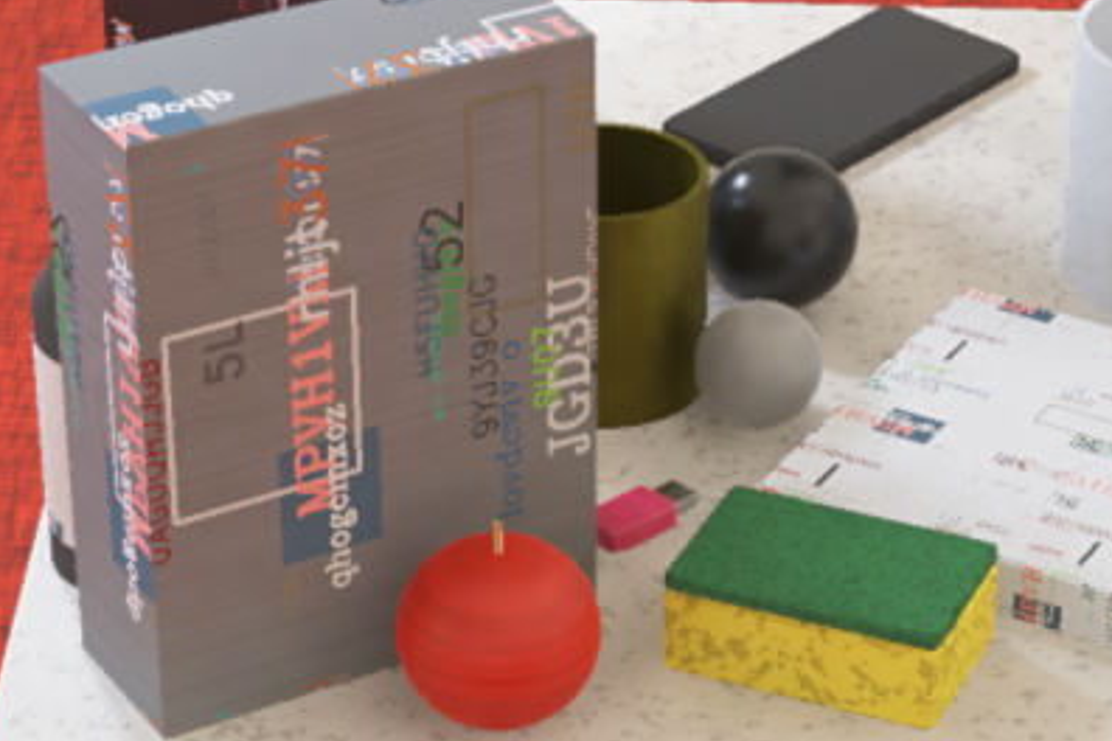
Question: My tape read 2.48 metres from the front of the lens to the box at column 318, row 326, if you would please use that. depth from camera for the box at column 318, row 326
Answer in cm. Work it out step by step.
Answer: Distance = 248.0 cm, as given
Answer: 248.0 cm
